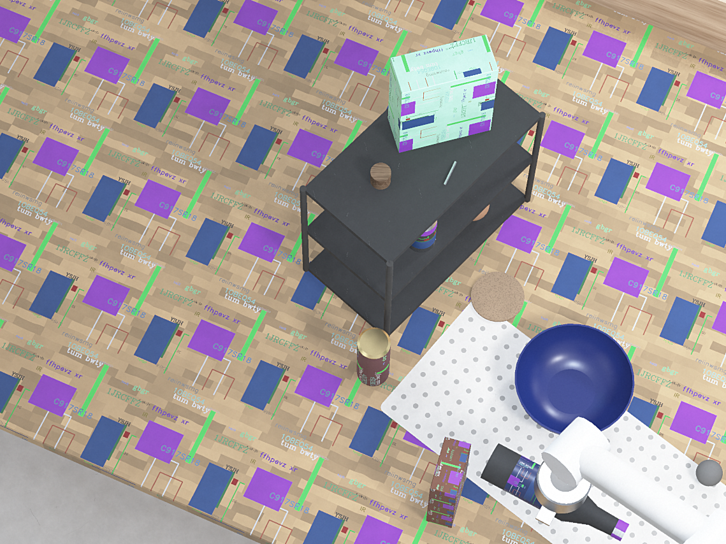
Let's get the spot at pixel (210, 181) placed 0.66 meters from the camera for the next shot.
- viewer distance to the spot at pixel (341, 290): 3.7 meters.
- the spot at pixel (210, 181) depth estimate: 3.79 meters.
